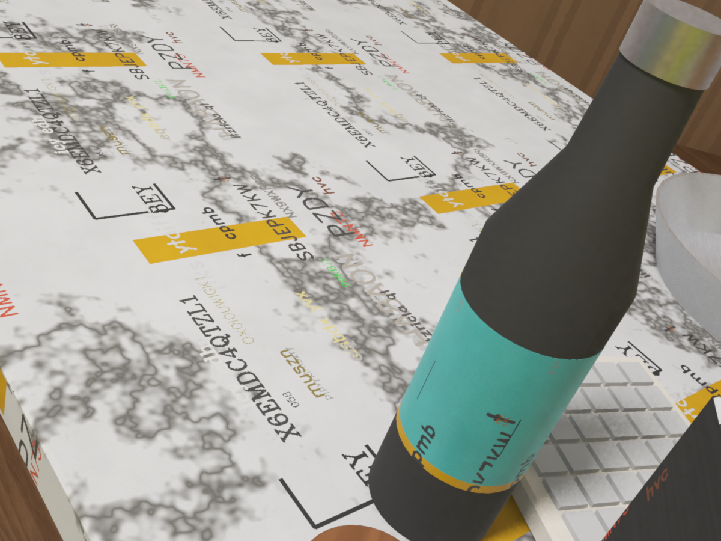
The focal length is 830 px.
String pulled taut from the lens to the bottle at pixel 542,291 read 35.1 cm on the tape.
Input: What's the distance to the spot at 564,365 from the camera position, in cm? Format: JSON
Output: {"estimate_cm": 37.2}
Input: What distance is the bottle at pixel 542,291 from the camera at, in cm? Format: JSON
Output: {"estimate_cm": 35.1}
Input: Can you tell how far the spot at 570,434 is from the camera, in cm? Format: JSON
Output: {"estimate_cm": 52.4}
